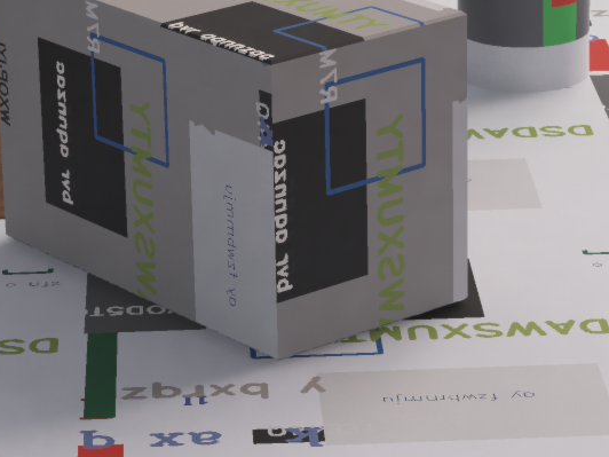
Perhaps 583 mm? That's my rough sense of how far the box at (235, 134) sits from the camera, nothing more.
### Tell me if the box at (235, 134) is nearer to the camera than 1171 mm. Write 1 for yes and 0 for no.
1

